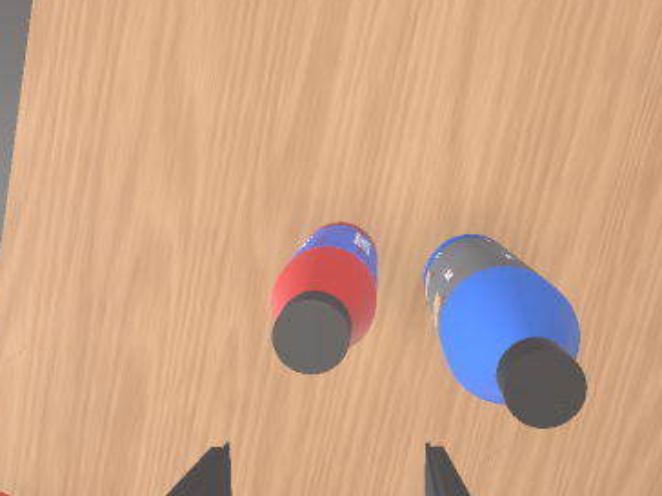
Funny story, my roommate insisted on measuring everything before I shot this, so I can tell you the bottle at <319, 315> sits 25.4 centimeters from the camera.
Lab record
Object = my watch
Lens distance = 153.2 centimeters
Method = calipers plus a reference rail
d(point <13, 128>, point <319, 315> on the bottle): 143.5 centimeters.
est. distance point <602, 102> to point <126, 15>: 38.2 centimeters.
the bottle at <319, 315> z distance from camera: 25.4 centimeters.
